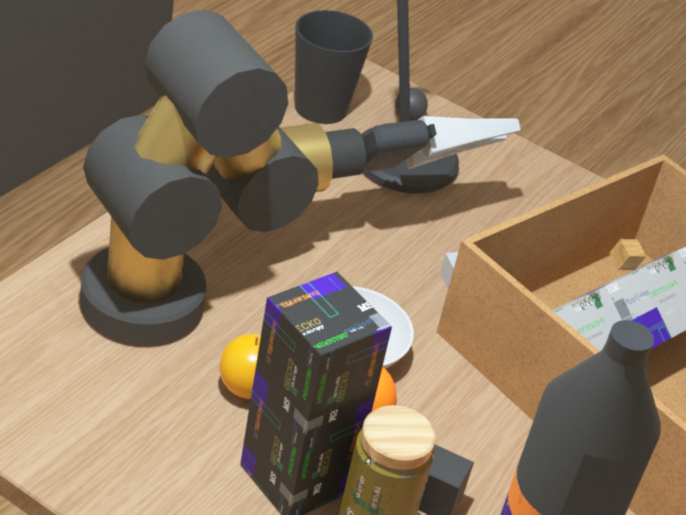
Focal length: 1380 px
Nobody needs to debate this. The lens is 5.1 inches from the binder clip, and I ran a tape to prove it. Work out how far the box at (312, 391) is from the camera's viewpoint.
The box at (312, 391) sits about 42.1 inches away.
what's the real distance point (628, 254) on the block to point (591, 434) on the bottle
The distance is about 18.5 inches.
